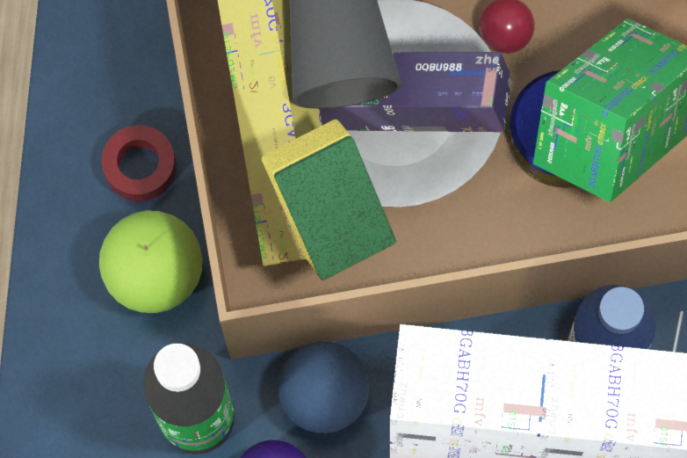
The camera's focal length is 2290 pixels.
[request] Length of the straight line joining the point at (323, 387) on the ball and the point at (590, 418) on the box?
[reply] It's about 0.23 m.
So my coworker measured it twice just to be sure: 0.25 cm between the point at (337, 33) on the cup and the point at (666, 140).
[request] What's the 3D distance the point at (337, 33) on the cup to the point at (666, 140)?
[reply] 0.25 cm can't be right. It looks like about 0.25 m.
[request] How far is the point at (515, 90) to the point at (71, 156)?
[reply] That's roughly 0.34 m.
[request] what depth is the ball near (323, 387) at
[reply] I'd estimate 1.64 m.
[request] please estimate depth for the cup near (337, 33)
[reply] 1.61 m from the camera.
